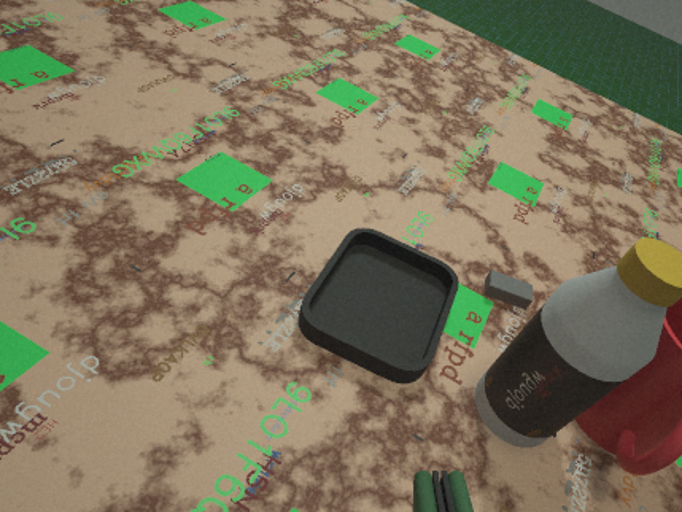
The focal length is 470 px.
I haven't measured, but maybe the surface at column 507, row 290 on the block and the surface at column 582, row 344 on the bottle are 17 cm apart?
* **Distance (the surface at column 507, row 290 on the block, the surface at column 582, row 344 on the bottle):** 14 cm
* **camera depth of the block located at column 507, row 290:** 35 cm
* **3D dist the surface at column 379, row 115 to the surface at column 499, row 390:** 34 cm
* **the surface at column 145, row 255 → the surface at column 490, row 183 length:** 33 cm
